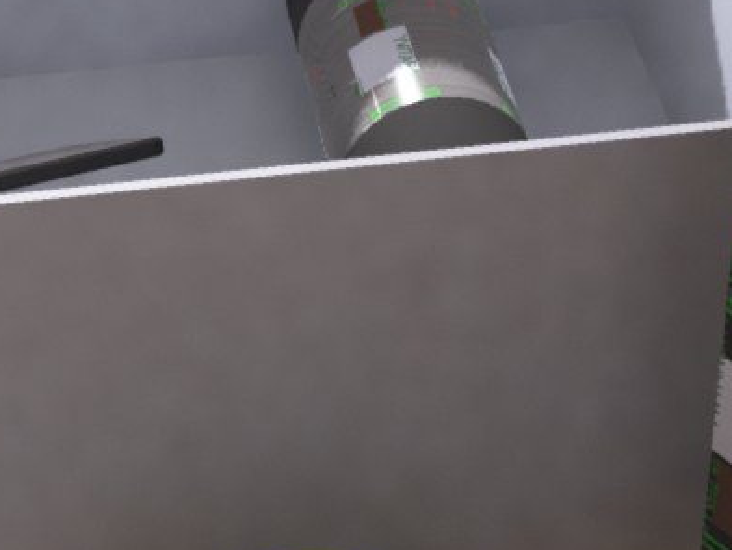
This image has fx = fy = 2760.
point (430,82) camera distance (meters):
1.195
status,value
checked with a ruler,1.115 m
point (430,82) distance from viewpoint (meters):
1.115
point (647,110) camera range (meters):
1.242
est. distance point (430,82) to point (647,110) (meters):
0.162
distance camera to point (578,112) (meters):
1.241
